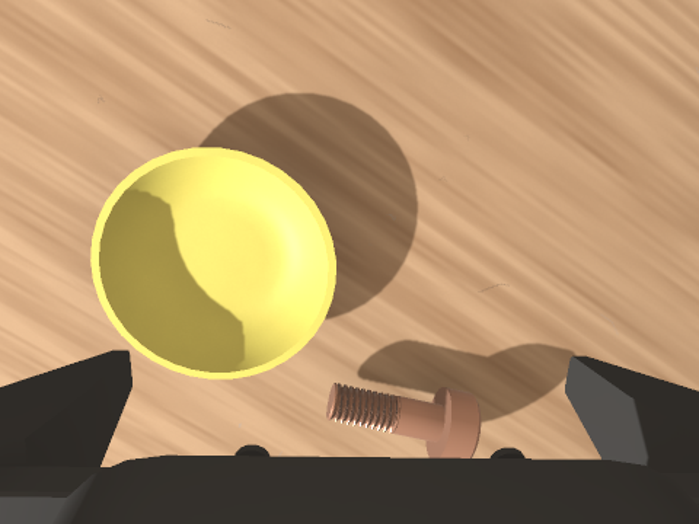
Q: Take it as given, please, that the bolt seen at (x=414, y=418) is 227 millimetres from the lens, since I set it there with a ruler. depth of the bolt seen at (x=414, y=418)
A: 227 millimetres
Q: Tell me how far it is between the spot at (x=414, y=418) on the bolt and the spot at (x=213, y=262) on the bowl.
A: 100 millimetres
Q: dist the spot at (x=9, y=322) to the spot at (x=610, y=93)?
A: 249 millimetres
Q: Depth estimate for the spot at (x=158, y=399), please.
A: 243 millimetres
